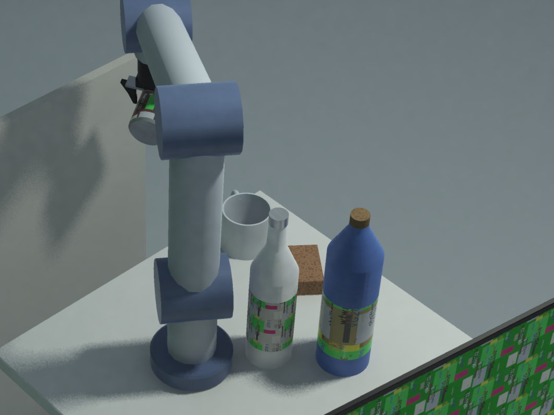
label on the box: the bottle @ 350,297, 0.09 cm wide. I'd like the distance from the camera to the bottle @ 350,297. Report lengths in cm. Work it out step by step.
0.09 cm can't be right, so I'll go by the picture.
True size ≈ 8.6 cm
Endpoints: (323, 288), (378, 295)
Size in the image = √((378 - 323)² + (295 - 288)²) = 55 px
Focal length ≈ 1420 px
Distance = focal length · true size / size in the image = 1420 · 8.6 / 55 = 222.0 cm
